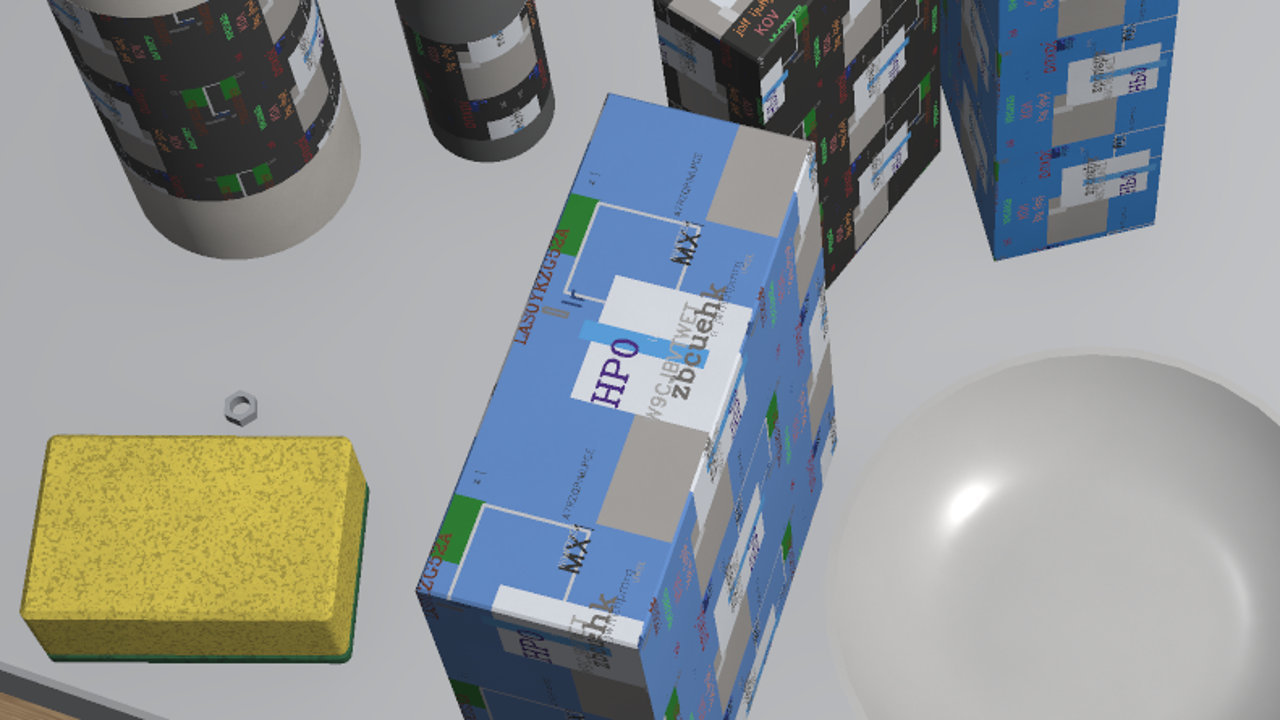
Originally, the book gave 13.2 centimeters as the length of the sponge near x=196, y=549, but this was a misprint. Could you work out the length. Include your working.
Distance from the camera ≈ 98.9 cm
Opposite edges: (29, 549), (363, 549)
Size in pixels = 363 − 29 = 334 px
Focal length ≈ 3250 px
Real size = distance from the camera × size in pixels ÷ focal length = 98.9 × 334 ÷ 3250 = 10.2 cm
